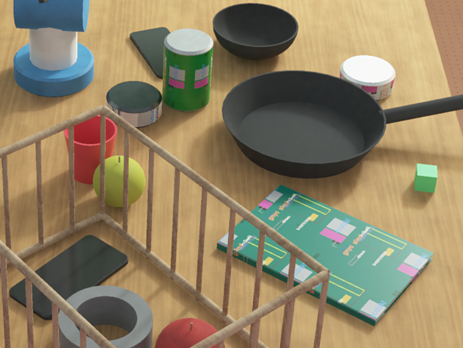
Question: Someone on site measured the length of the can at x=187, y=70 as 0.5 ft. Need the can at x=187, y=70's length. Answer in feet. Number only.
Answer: 0.5

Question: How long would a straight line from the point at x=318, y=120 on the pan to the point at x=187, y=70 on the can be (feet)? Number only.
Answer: 0.9

